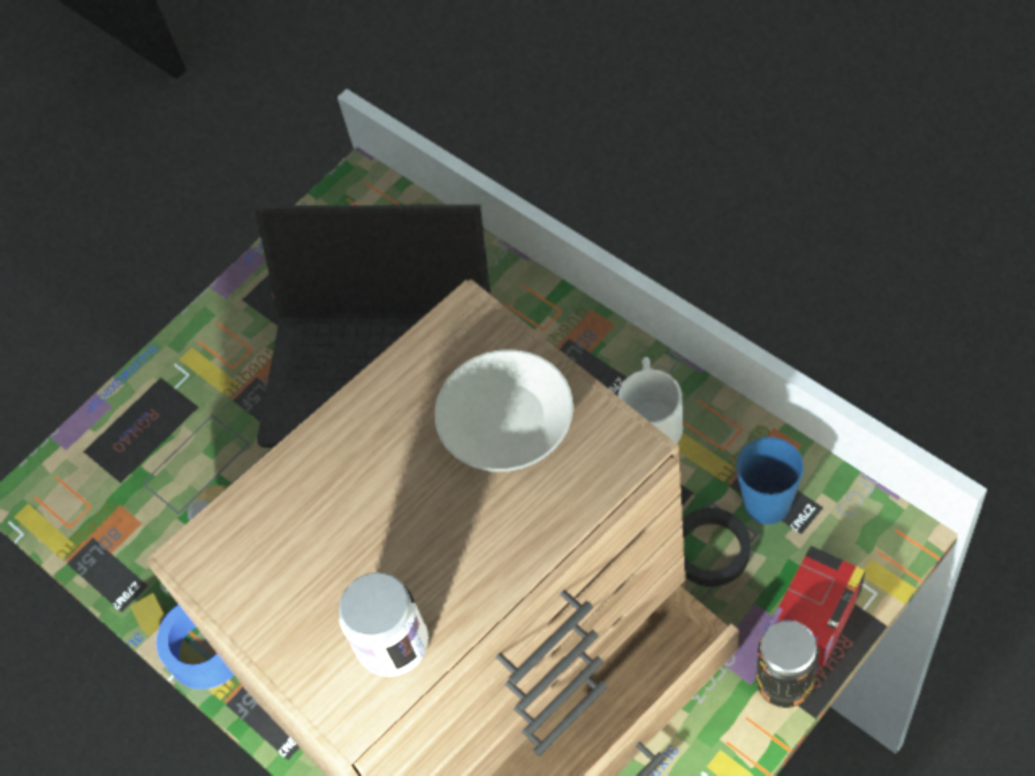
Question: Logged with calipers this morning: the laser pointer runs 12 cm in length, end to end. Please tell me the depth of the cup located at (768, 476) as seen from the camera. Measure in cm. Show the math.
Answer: Physical span ≈ 11.3 cm
Endpoints: (769, 437), (769, 522)
Apparent span = 522 - 437 = 85 px
Focal length ≈ 1560 px
Depth = focal length × physical span / apparent span = 1560 × 11.3 / 85 = 207.4 cm
